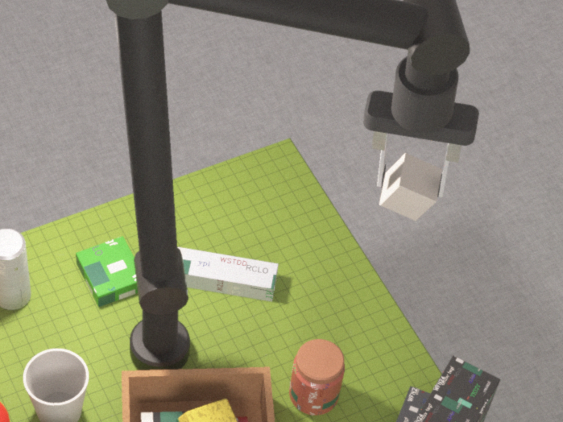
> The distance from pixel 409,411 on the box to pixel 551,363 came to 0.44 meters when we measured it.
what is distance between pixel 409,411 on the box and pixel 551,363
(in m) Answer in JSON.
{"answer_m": 0.44}
